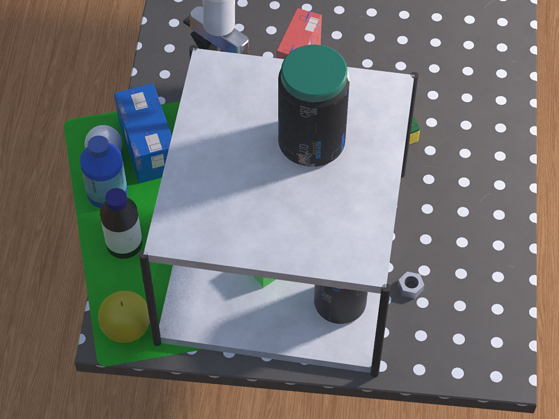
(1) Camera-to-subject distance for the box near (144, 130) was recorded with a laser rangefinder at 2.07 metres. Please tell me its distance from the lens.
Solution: 2.07 metres
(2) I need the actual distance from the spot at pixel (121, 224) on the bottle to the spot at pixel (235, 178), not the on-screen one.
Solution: 0.23 metres
